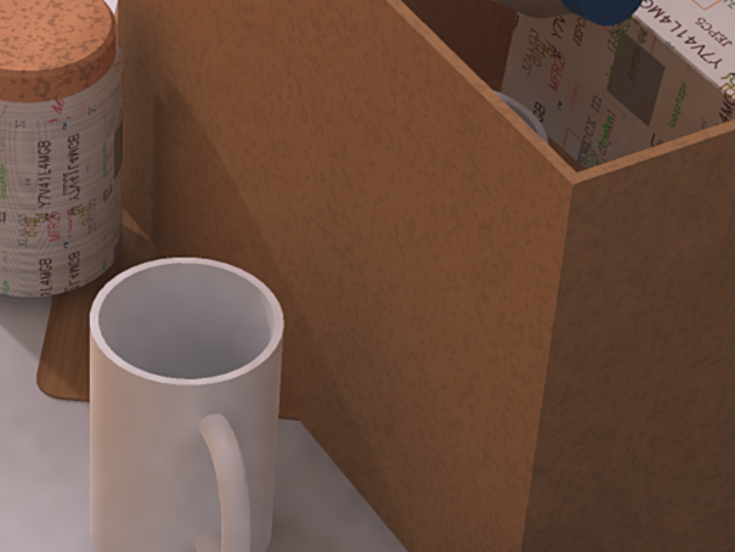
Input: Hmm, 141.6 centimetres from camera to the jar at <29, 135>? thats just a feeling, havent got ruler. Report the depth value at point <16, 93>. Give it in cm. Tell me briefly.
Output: About 109.1 centimetres from the camera.
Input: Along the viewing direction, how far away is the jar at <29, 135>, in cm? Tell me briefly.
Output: Maybe 110 centimetres.
